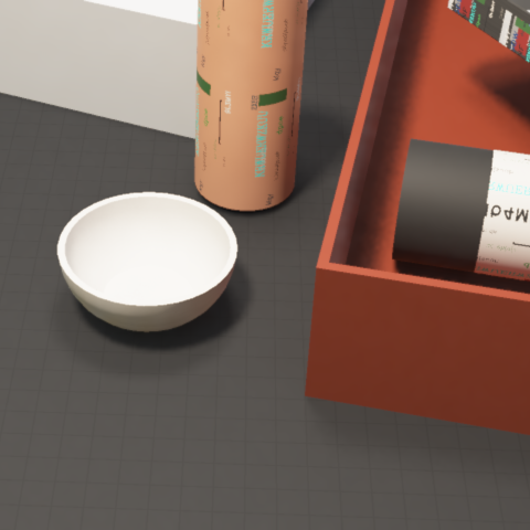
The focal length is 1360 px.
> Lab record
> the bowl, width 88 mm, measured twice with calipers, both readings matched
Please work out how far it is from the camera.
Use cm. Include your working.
True span ≈ 8.8 cm (given)
Edge pixels: (60, 261), (234, 261)
Span in the image = 234 - 60 = 174 px
Distance = focal length · true span / span in the image = 1360 · 8.8 / 174 = 68.8 cm
